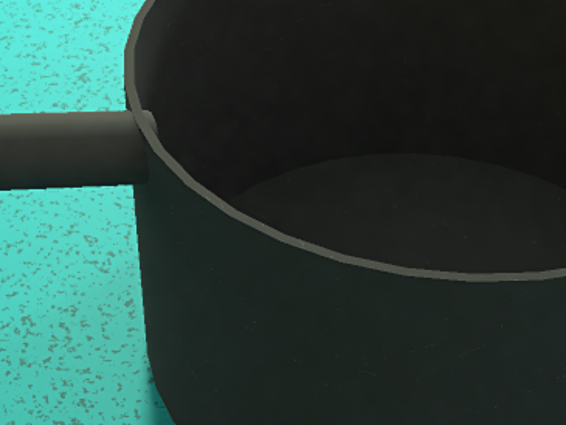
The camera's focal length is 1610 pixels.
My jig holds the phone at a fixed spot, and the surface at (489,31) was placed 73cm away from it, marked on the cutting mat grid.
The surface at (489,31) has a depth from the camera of 73cm.
